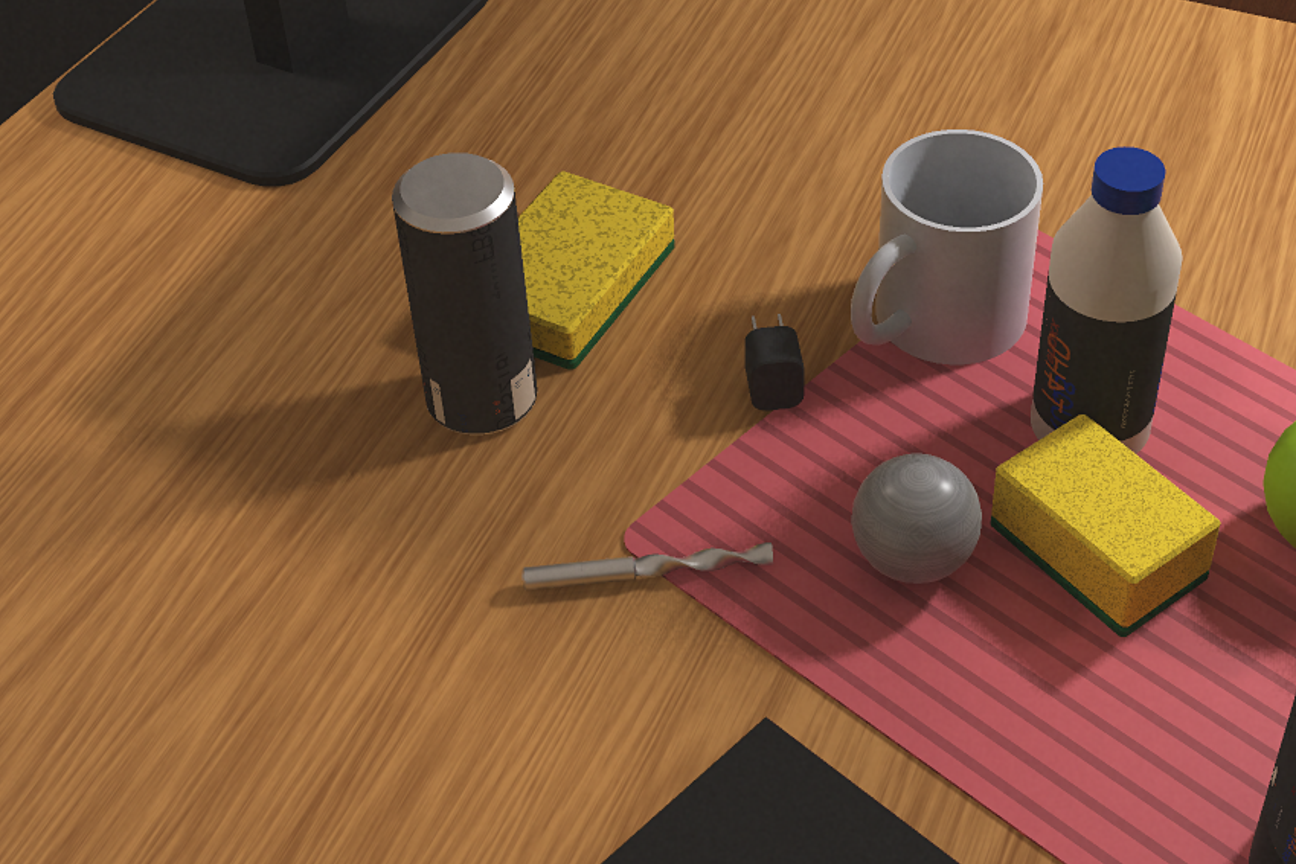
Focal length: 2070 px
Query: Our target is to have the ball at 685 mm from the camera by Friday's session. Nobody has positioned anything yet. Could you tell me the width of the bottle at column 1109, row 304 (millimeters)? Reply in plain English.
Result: In reality, the bottle at column 1109, row 304 is 56 millimetres wide.
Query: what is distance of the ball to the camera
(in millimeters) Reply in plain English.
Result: The ball has a depth from the camera of 876 millimetres.
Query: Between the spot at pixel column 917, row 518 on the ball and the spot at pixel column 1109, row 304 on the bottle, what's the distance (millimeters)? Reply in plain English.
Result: A string stretched from the spot at pixel column 917, row 518 on the ball to the spot at pixel column 1109, row 304 on the bottle would measure 126 millimetres.
